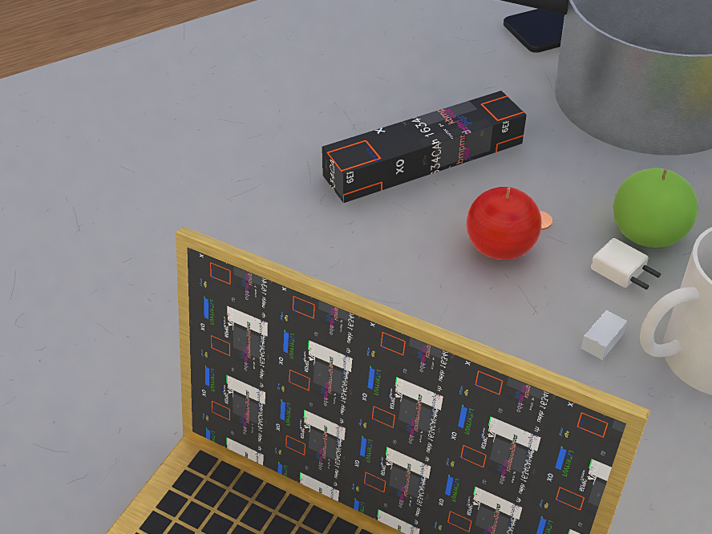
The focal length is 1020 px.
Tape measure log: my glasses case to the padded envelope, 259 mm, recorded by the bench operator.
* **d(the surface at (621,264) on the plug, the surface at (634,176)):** 79 mm
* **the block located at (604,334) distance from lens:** 813 mm
